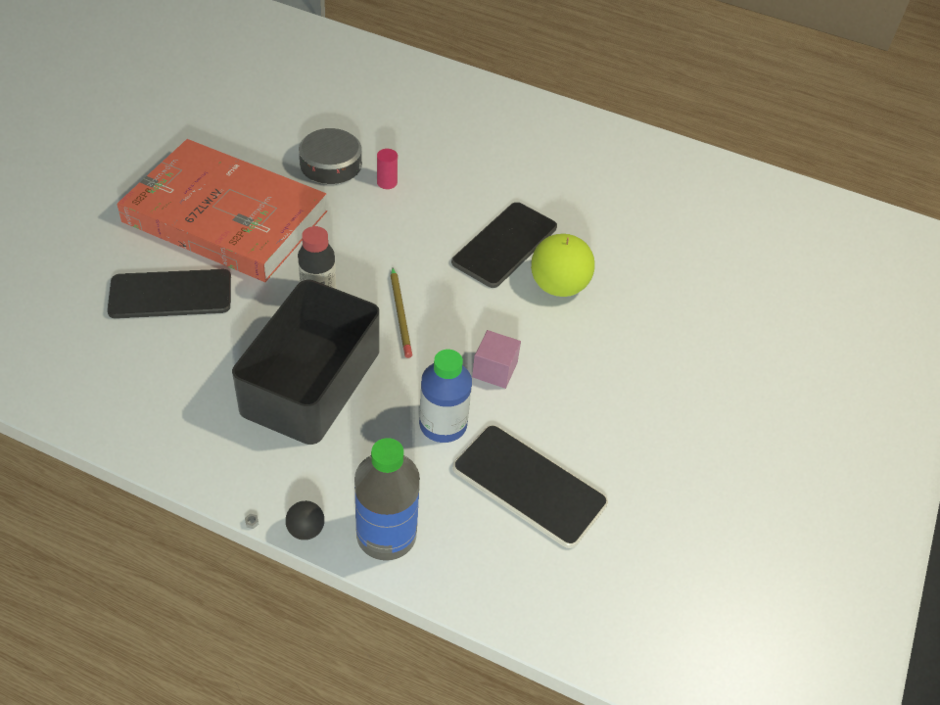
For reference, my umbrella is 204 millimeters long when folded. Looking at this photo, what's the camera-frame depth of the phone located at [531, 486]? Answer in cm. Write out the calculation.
Real span ≈ 15.9 cm
Opposite edges: (470, 444), (591, 525)
Apparent span = sqrt((591 - 470)^2 + (525 - 444)^2) = 146 px
Focal length ≈ 1050 px
Distance from the camera = focal length * real span / apparent span = 1050 * 15.9 / 146 = 114.3 cm
